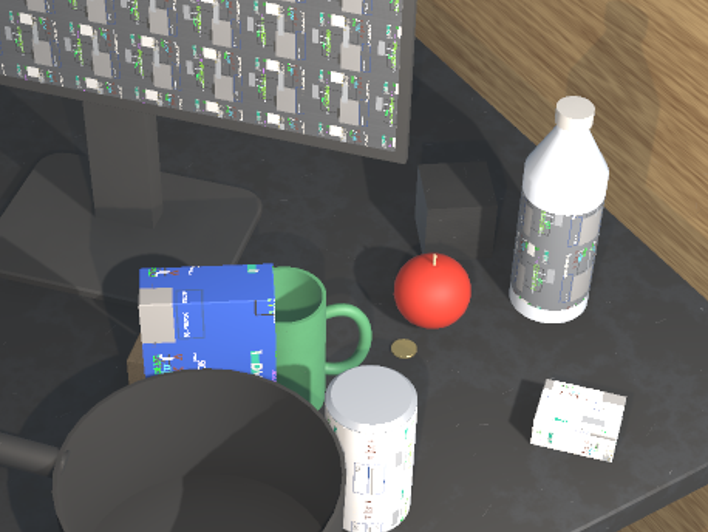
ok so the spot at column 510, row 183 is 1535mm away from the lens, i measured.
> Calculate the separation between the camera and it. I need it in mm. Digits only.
1535
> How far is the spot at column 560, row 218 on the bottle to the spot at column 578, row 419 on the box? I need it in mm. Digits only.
163
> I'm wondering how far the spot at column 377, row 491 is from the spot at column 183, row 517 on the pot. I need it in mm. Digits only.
154
